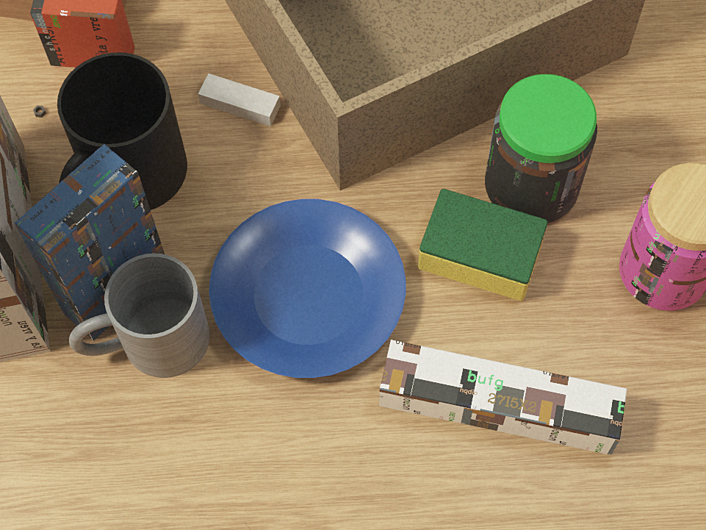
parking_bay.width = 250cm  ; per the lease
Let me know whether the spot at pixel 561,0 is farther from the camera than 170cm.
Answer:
nope
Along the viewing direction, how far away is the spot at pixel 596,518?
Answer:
about 98.3cm
